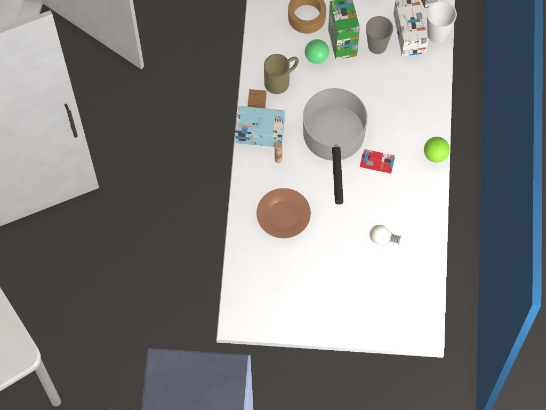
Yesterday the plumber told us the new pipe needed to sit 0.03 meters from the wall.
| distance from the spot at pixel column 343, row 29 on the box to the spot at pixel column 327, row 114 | 0.24 meters. |
